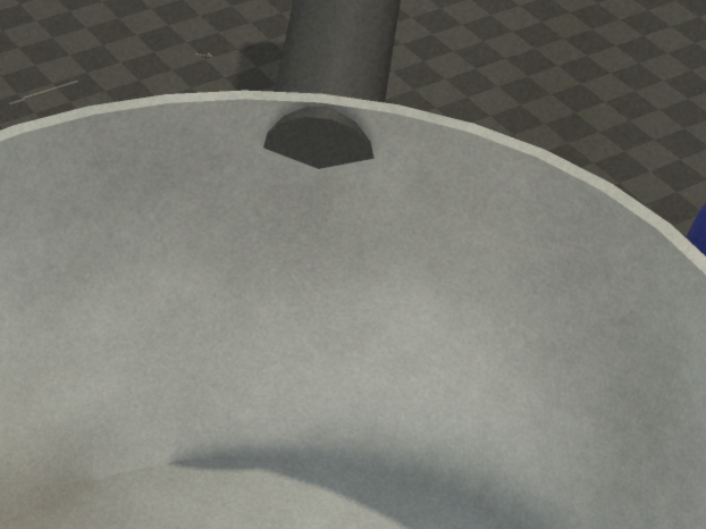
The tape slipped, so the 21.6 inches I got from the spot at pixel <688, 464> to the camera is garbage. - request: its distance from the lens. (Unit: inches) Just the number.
13.3
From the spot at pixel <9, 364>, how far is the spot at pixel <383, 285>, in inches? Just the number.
3
